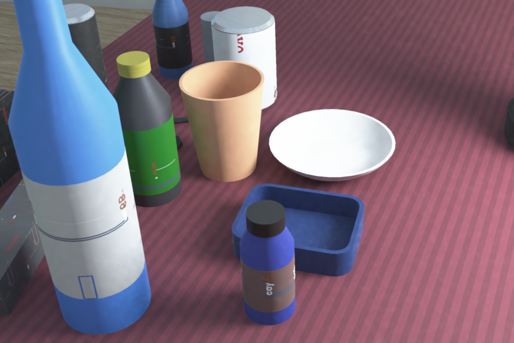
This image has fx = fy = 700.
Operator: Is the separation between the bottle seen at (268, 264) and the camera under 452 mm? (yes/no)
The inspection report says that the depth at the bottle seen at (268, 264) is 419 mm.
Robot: yes
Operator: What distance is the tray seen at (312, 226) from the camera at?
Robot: approximately 524 mm
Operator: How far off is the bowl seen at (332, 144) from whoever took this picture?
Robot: approximately 613 mm
